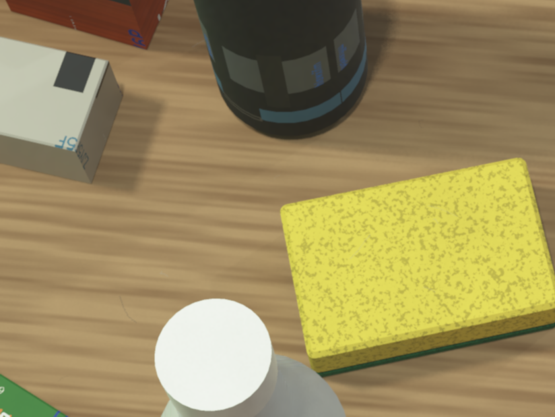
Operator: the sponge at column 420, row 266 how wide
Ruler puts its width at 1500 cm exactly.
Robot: It looks closer to 6.8 cm, so I'd double-check that 1500 cm.
